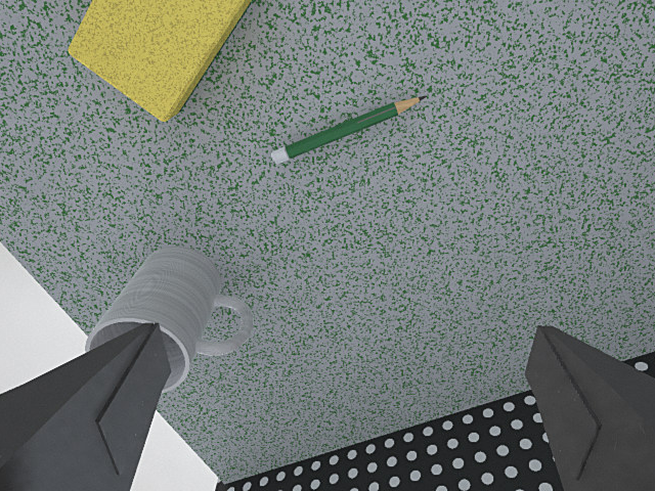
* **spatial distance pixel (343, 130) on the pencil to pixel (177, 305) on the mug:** 17 cm
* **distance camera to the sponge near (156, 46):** 28 cm
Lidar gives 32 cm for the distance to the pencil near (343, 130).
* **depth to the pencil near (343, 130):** 32 cm
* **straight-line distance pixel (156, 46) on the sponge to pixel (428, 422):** 44 cm
